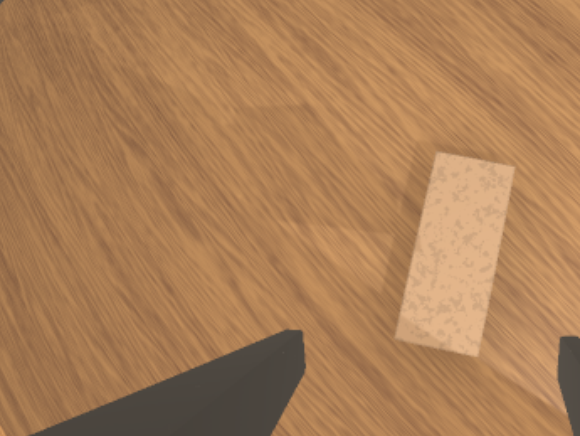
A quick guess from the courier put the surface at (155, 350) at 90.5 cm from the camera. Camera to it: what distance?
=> approximately 30.5 cm
